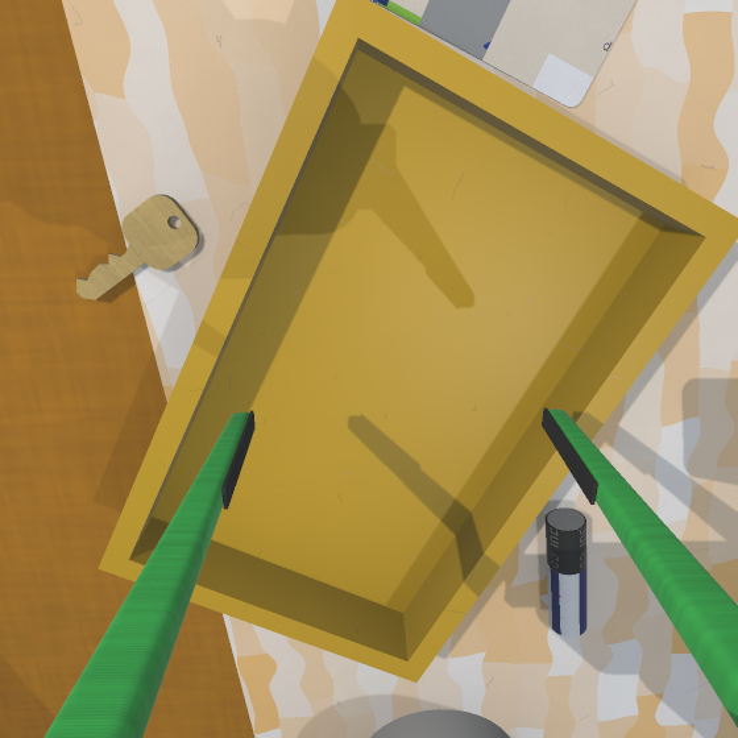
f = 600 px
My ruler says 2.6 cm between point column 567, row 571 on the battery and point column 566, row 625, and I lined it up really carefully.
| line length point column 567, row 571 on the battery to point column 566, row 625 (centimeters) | 2.6 |
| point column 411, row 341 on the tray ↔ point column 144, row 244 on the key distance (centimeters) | 8.8 |
